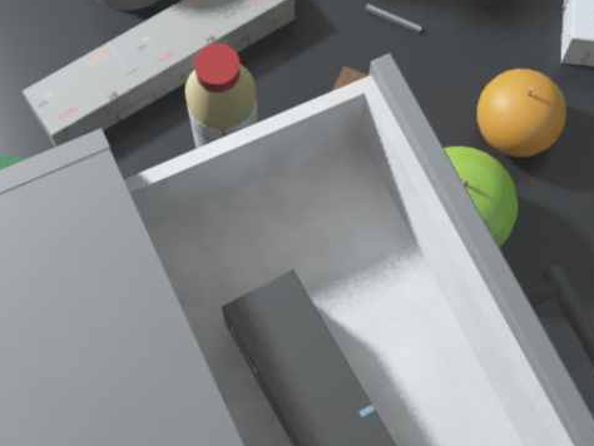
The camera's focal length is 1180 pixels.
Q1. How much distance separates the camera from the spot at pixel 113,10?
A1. About 93.7 cm.

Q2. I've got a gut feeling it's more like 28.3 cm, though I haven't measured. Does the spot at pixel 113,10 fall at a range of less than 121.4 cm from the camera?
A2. Yes.

